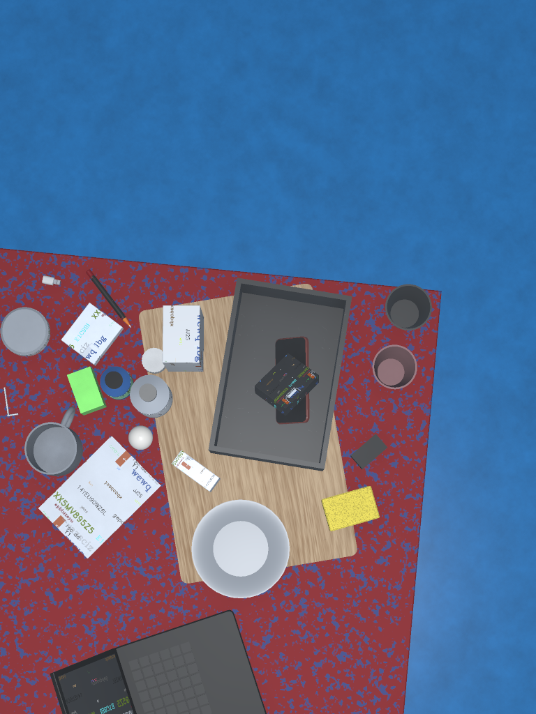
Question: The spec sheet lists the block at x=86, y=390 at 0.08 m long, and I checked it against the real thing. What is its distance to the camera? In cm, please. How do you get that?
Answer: Actual size: about 8.0 cm (your figure)
Edge pixels: (79, 370), (94, 411)
Size in pixels = sqrt((94 - 79)^2 + (411 - 370)^2) = 44 px
Focal length: about 1740 px
Depth = focal length * actual size / size in pixels = 1740 * 8.0 / 44 = 316.4 cm
